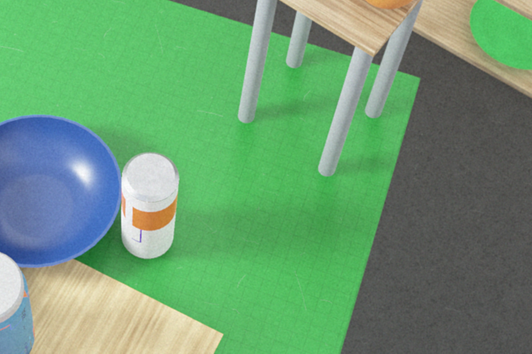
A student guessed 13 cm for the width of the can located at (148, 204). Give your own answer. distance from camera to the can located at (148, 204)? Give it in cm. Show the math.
Physical size ≈ 5.1 cm
Edges: (122, 204), (175, 206)
Apparent size = √((175 − 122)² + (206 − 204)²) = 53 px
Focal length ≈ 1150 px
Depth = focal length × physical size / apparent size = 1150 × 5.1 / 53 = 110.7 cm
